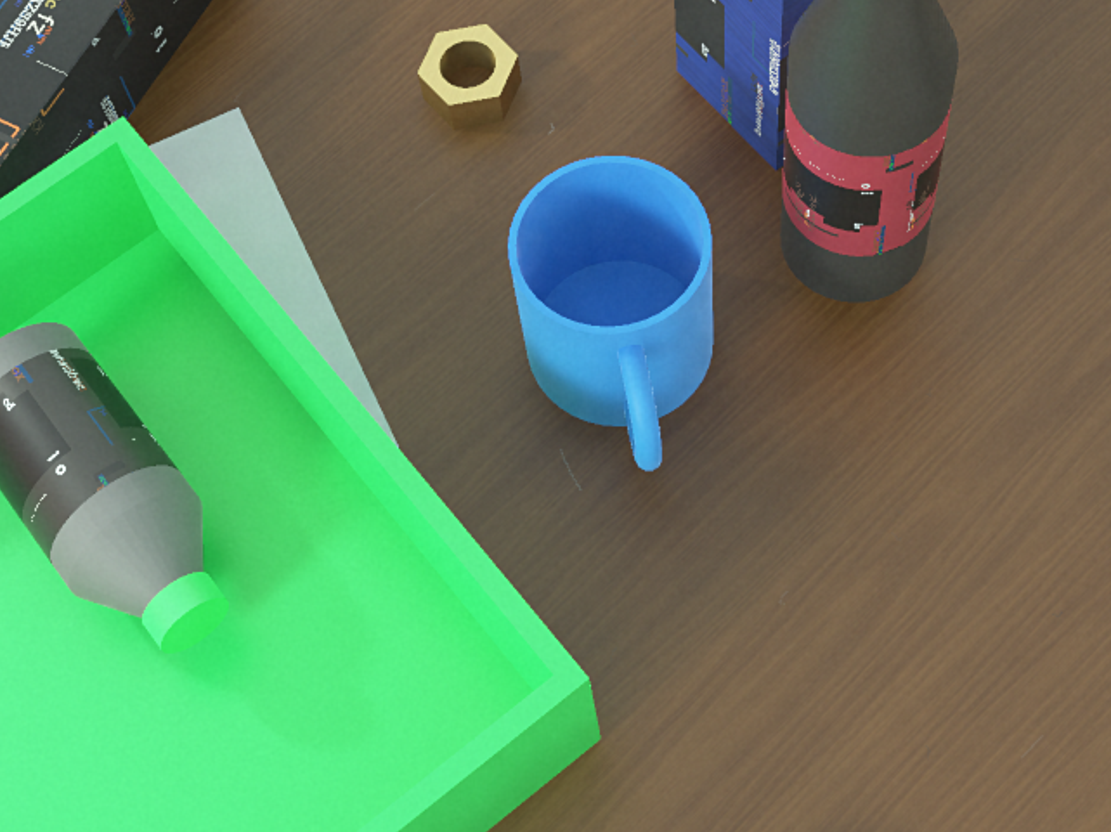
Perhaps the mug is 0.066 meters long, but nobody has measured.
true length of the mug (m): 0.109
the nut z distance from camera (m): 0.914
